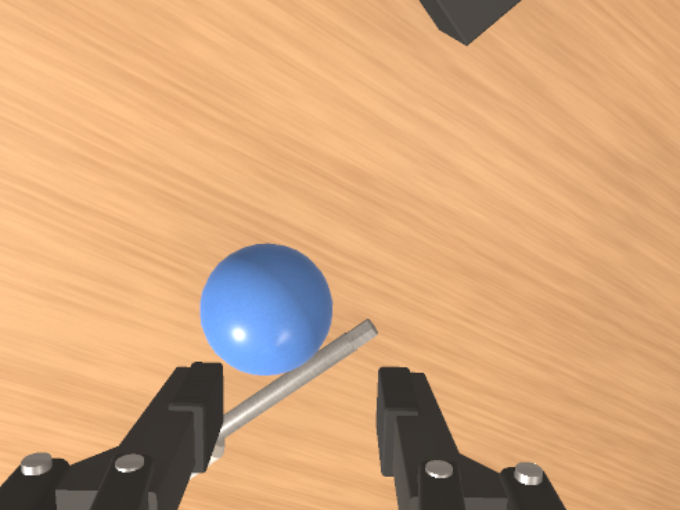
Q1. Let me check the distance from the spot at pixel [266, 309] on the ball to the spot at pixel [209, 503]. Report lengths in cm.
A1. 13.2 centimeters

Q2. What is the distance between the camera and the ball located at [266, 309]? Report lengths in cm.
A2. 19.2 centimeters

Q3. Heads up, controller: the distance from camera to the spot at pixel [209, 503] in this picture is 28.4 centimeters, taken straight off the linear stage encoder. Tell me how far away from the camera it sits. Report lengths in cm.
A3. 28.4 centimeters

